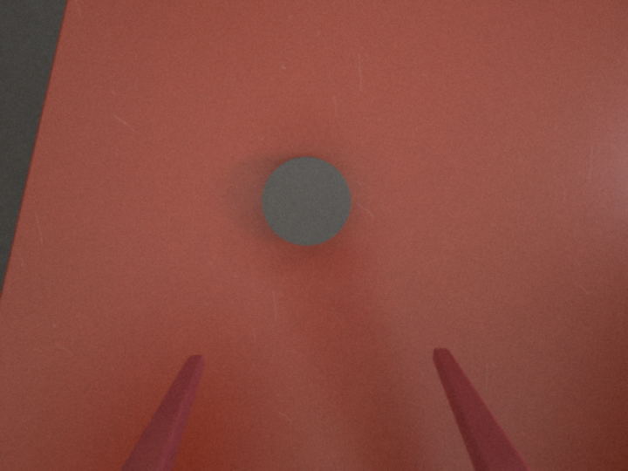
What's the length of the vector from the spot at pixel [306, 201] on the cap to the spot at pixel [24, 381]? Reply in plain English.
~0.239 metres
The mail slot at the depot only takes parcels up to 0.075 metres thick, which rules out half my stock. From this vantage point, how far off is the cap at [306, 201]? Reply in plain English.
I'd say 0.255 metres.
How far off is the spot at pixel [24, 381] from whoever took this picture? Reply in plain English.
Close to 0.292 metres.
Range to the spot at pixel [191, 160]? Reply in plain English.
Approximately 0.264 metres.
